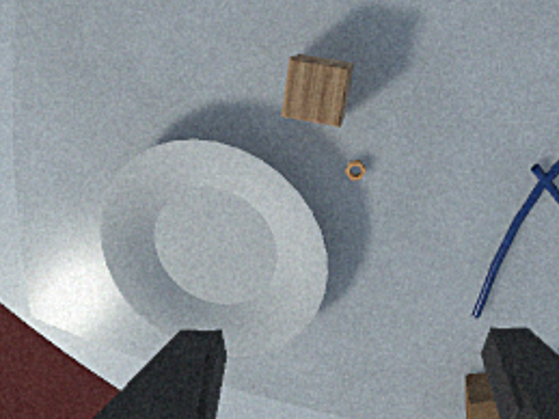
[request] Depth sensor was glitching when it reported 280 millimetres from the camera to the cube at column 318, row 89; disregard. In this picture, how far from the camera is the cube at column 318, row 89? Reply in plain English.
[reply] It's roughly 209 millimetres from the lens.
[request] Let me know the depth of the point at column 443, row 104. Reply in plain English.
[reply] 226 millimetres or so.
